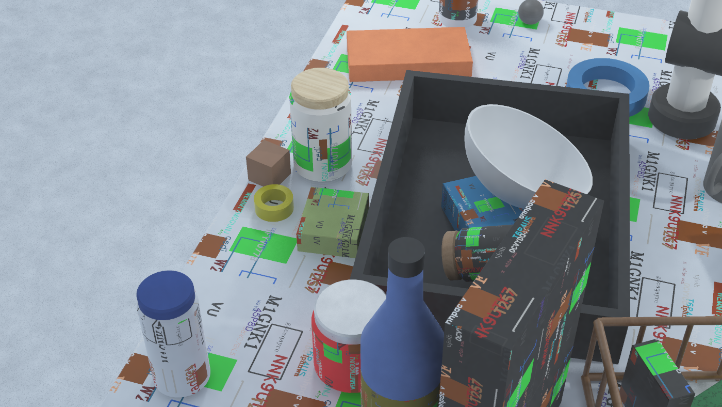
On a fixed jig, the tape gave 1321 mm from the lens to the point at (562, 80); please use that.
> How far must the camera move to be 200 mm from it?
Going by the figure you gave, it's 1121 mm.
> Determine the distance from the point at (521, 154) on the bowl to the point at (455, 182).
It comes to 82 mm.
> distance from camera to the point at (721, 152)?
The depth is 1117 mm.
